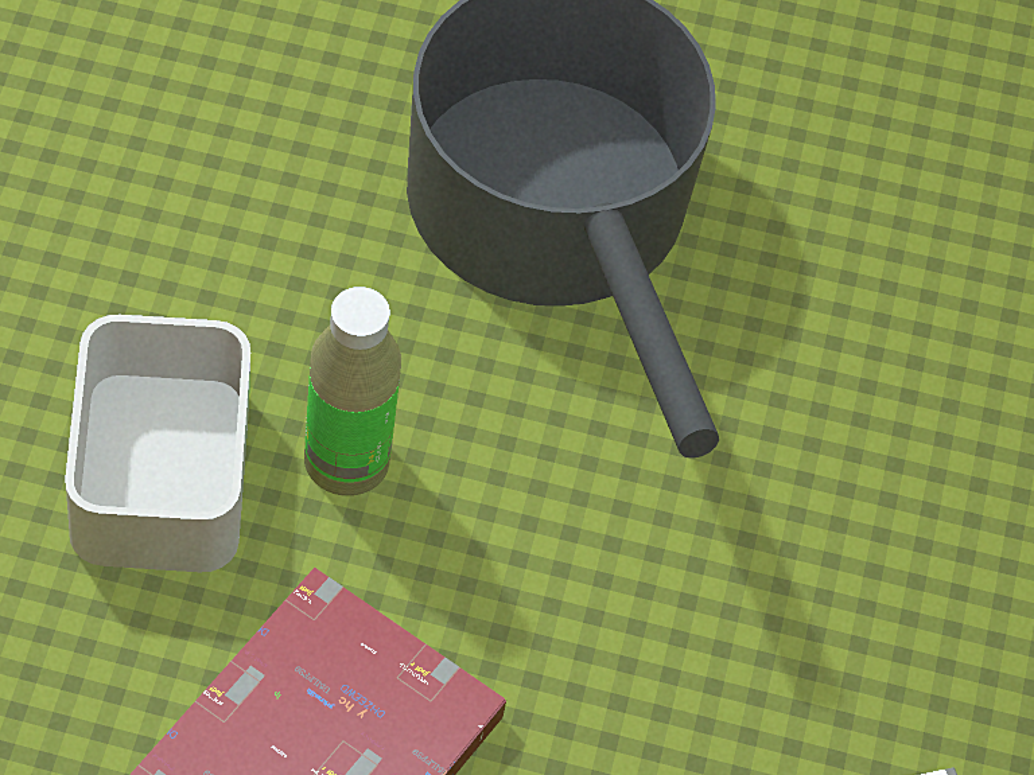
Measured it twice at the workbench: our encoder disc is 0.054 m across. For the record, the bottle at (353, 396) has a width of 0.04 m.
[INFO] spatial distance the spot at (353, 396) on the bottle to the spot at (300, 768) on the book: 0.17 m
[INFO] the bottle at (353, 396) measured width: 0.04 m
